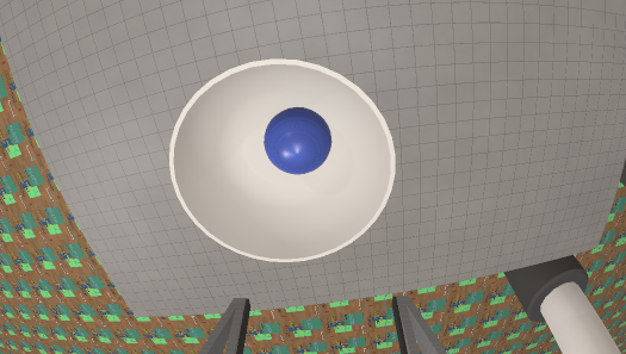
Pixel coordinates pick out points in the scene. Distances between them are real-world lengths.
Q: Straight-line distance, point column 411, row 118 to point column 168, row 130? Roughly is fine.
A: 18 centimeters or so.
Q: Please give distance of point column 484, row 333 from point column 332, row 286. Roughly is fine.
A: It comes to 149 centimeters.
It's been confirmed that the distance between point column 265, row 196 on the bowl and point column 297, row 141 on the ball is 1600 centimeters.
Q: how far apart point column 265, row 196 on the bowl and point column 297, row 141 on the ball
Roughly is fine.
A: I think there's been a mix-up: it looks like 8 centimeters, not 1600 centimeters.
